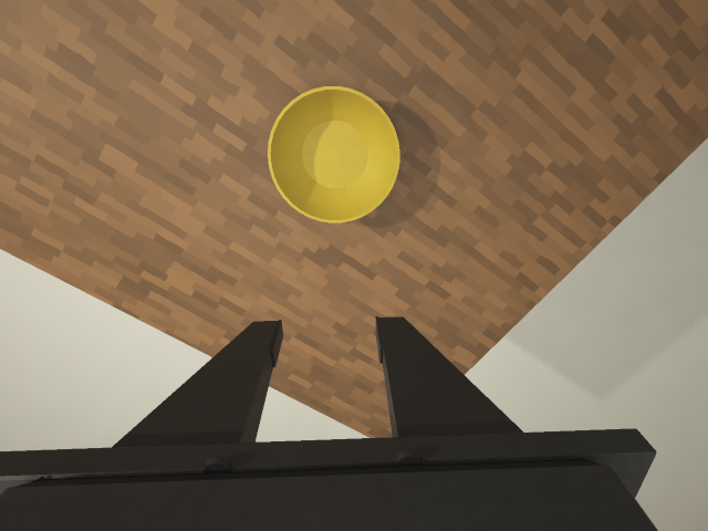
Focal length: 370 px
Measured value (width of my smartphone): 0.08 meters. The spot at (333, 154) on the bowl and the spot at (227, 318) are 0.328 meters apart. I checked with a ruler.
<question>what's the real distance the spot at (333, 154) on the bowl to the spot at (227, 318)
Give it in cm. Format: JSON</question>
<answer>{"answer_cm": 32.8}</answer>
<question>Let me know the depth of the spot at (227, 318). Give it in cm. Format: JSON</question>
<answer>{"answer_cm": 62.4}</answer>
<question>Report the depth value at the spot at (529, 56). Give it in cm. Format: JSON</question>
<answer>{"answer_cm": 47.8}</answer>
